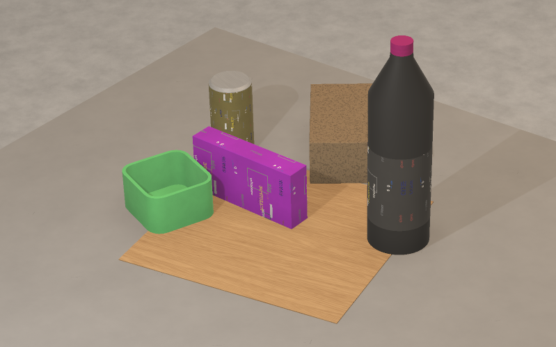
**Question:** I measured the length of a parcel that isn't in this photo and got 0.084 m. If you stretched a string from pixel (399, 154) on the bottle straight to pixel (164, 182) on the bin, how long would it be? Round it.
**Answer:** About 0.4 m, straight-line.

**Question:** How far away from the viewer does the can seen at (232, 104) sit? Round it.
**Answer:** It's 2.3 m away.

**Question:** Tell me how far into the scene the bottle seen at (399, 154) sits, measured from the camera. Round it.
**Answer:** The bottle seen at (399, 154) sits about 2.1 m away.

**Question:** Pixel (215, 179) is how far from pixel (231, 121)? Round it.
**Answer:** I get 0.1 m.

